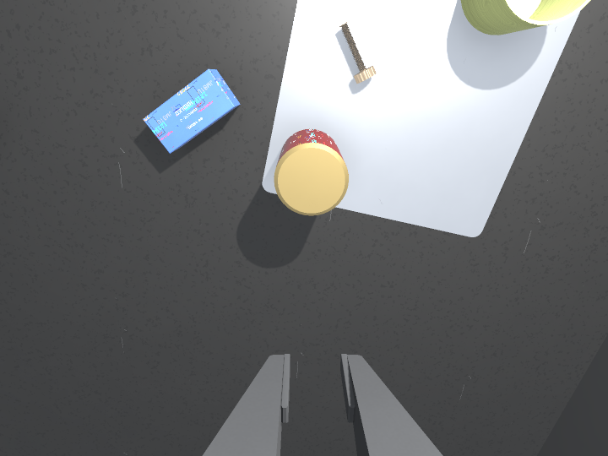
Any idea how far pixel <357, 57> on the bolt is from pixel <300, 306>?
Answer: 13.4 in.
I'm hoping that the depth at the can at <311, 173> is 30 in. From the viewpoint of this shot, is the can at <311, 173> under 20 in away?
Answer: Yes.
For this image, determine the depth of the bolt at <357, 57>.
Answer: 16.1 in.
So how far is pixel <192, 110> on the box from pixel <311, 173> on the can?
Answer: 6.1 in.
